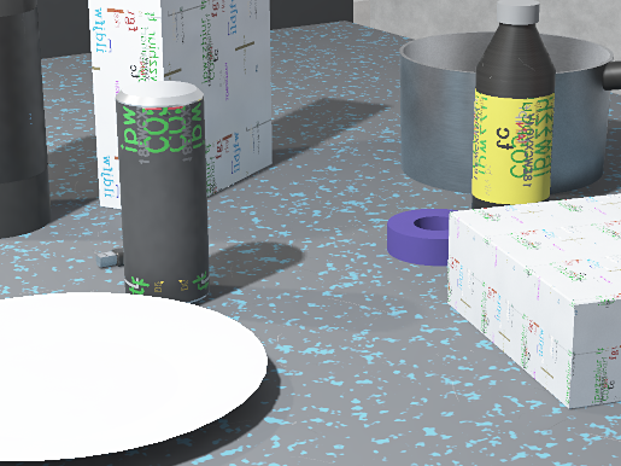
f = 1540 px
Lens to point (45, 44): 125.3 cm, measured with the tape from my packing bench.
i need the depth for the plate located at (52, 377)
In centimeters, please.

About 63.9 cm

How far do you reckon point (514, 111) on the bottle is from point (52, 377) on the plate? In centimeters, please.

About 30.7 cm

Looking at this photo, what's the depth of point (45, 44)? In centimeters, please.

125.3 cm

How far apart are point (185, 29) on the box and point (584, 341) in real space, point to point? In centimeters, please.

About 33.3 cm

